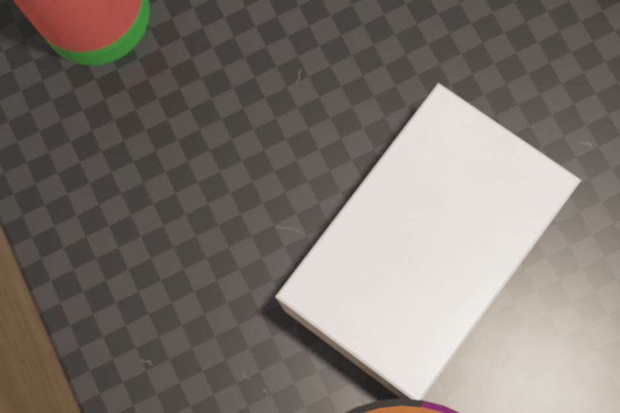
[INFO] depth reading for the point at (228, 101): 42cm.
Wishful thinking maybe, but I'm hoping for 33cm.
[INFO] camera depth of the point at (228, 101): 42cm.
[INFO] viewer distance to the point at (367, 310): 36cm.
